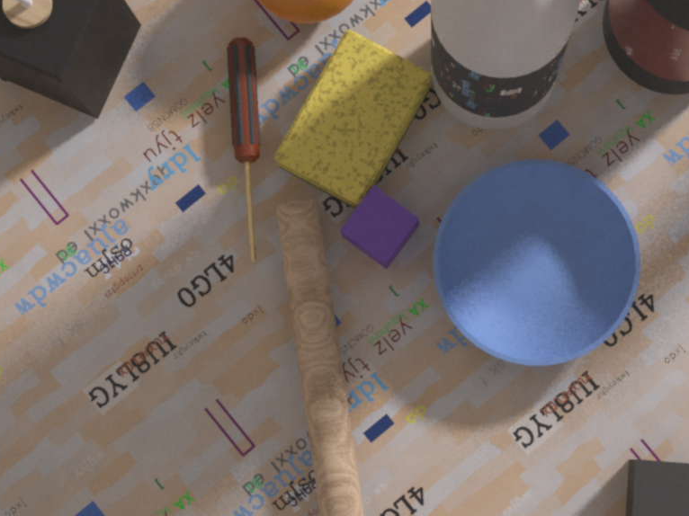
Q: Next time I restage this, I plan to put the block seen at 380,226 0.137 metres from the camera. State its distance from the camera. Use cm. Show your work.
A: Physical size ~ 3.6 cm
Opposite edges: (355, 209), (404, 245)
Apparent size = sqrt((404 - 355)**2 + (245 - 209)**2) = 61 px
Focal length ~ 1800 px
Depth = focal length * physical size / apparent size = 1800 * 3.6 / 61 = 106.2 cm
